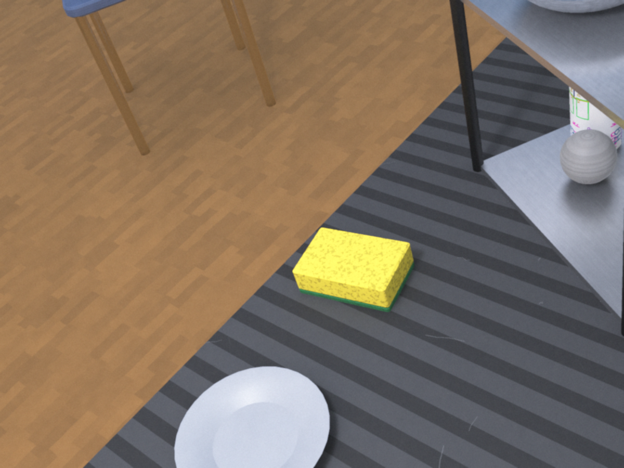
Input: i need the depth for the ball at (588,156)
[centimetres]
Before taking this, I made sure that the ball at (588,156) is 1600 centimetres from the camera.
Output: 1600 centimetres can't be right. It looks like about 80.6 centimetres.
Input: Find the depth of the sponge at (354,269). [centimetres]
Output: 80 centimetres
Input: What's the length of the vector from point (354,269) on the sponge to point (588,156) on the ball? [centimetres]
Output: 26.2 centimetres
